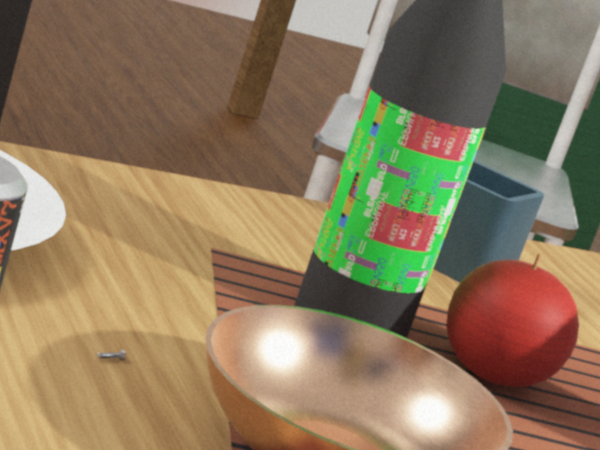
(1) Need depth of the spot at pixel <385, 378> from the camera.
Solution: about 75.6 centimetres
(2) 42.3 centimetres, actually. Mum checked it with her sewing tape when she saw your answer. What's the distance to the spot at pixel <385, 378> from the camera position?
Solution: 42.3 centimetres
